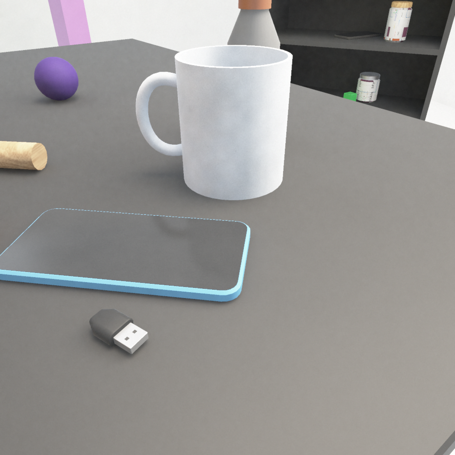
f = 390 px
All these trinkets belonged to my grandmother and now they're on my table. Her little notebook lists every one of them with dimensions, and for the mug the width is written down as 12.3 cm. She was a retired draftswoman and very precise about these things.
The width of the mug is 12.3 cm.
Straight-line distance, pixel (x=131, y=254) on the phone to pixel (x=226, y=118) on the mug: 11.7 cm.
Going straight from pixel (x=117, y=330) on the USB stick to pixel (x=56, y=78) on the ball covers 44.3 cm.
